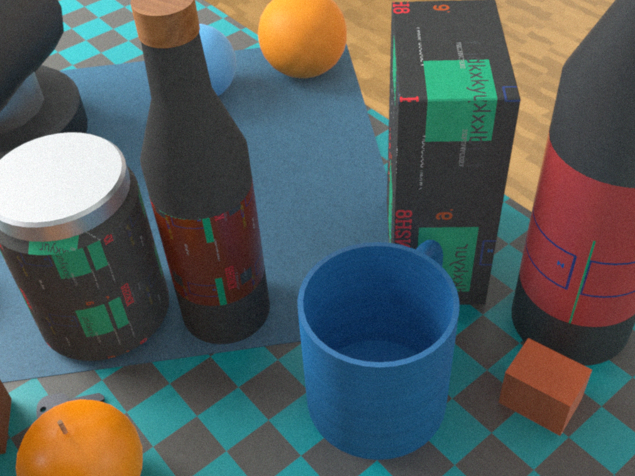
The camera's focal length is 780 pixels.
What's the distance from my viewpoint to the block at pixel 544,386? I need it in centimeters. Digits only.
44.1
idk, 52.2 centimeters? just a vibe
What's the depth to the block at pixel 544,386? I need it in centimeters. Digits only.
44.1
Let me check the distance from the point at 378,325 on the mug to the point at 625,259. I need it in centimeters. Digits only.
15.4
